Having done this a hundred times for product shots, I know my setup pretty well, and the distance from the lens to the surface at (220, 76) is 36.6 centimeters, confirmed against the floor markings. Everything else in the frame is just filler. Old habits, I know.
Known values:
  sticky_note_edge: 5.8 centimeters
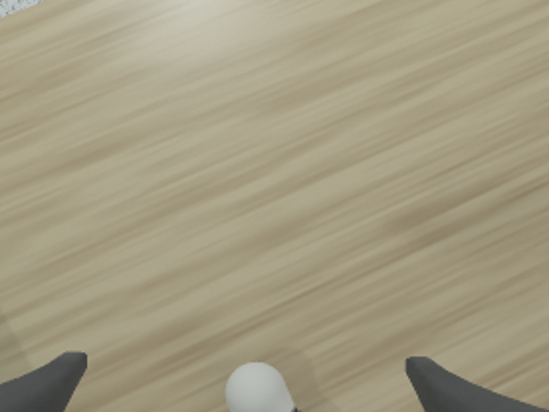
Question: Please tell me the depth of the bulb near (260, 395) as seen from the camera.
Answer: about 30.1 centimeters

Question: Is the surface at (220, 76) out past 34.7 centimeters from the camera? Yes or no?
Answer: yes

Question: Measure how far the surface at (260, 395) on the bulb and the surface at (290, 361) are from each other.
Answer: about 3.5 centimeters

